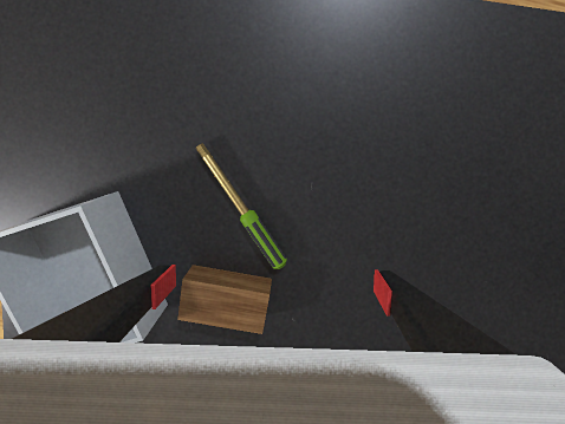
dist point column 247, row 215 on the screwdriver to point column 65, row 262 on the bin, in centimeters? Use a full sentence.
The vector from point column 247, row 215 on the screwdriver to point column 65, row 262 on the bin has a length of 17.5 centimetres.
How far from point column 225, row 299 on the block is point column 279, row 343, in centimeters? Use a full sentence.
From point column 225, row 299 on the block to point column 279, row 343 it is 8.1 centimetres.
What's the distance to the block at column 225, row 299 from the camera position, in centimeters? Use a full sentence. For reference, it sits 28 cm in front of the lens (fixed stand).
The camera is separated from the block at column 225, row 299 by 28 centimetres.
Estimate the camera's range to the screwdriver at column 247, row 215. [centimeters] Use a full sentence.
The distance from the camera to the screwdriver at column 247, row 215 is 27.6 centimetres.
